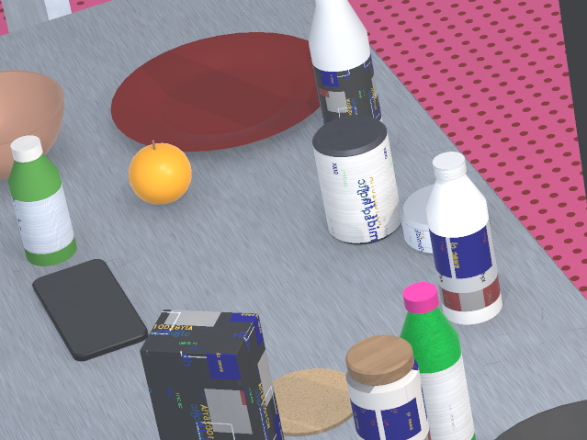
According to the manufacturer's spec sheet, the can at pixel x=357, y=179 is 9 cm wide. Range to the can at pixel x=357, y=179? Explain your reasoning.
Actual size: about 9.0 cm (from the question)
Opposite edges: (321, 186), (393, 173)
Apparent size = sqrt((393 - 321)^2 + (186 - 173)^2) = 73 px
Focal length: about 3310 px
Depth = focal length * actual size / apparent size = 3310 * 9.0 / 73 = 408.1 cm
